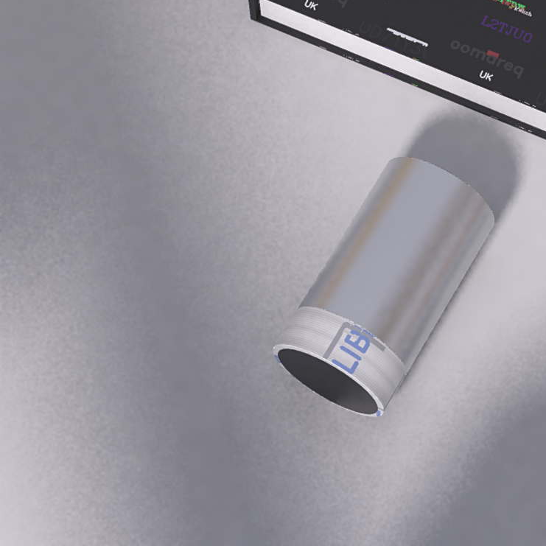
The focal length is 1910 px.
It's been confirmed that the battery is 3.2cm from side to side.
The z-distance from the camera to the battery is 48.1cm.
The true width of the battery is 3.2cm.
